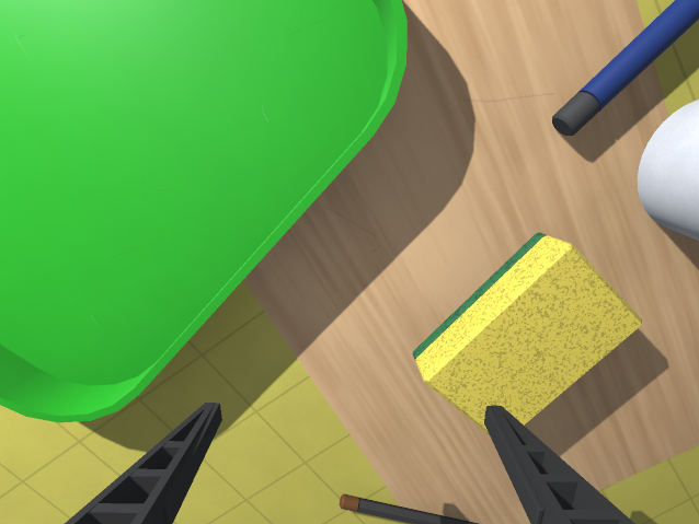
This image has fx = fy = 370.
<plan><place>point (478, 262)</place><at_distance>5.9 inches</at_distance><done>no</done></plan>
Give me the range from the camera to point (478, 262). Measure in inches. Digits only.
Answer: 7.1
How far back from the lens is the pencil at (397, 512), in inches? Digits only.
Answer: 8.4
